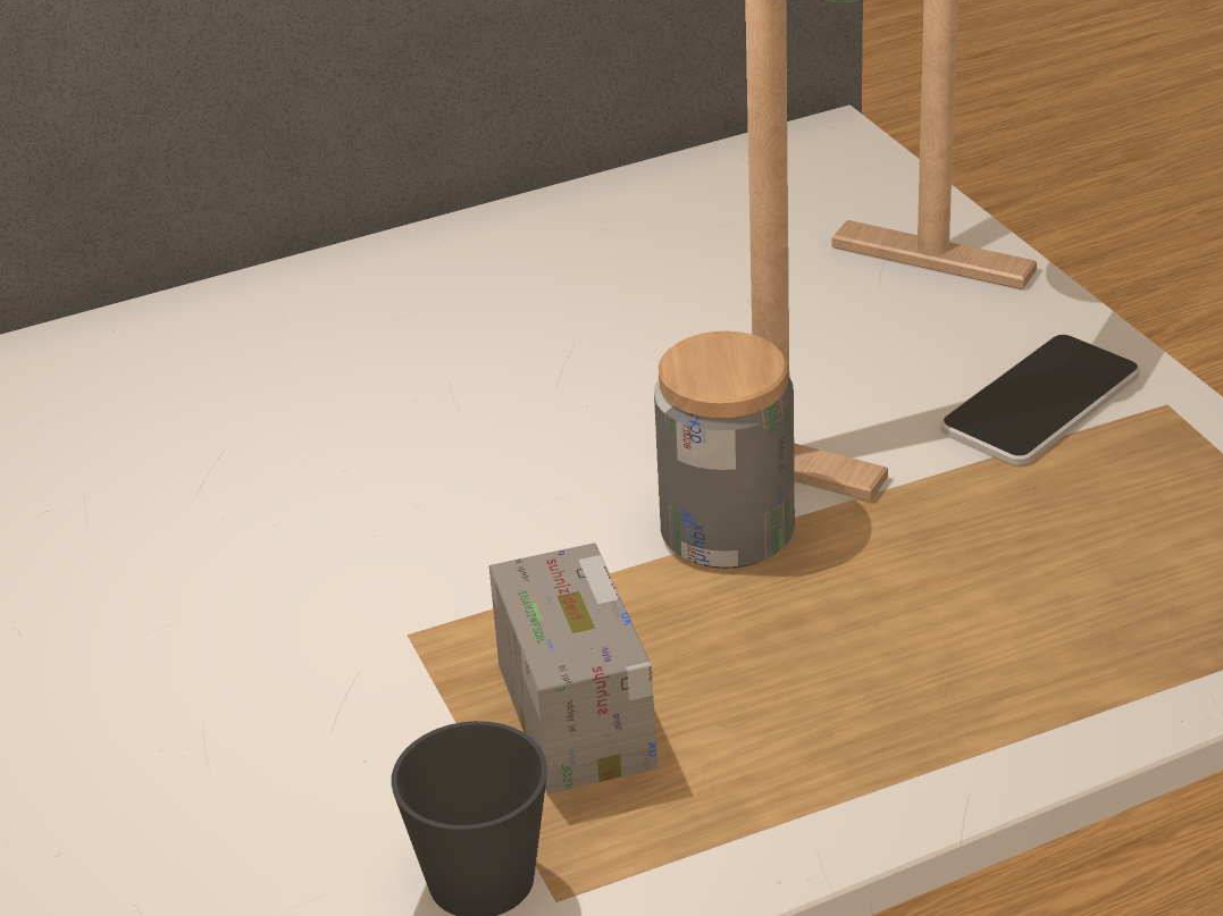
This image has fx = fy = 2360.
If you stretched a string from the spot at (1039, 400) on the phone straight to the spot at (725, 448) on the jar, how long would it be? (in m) about 0.3 m
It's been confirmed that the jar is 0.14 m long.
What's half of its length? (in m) 0.07 m
